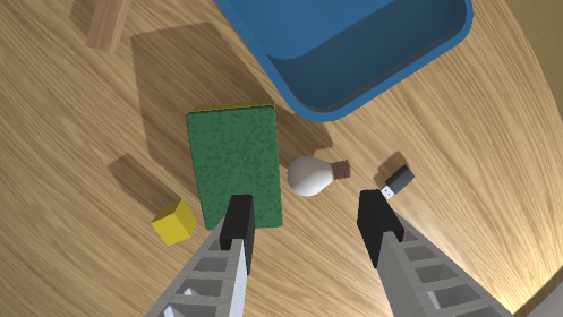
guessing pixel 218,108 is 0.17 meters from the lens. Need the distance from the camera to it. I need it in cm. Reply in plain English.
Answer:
The camera sees pixel 218,108 at a depth of 23.3 cm.
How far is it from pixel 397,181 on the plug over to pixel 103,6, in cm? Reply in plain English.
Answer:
The straight-line distance between pixel 397,181 on the plug and pixel 103,6 is 31.5 cm.
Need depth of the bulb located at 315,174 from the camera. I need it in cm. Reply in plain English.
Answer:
The bulb located at 315,174 has a depth from the camera of 24.7 cm.
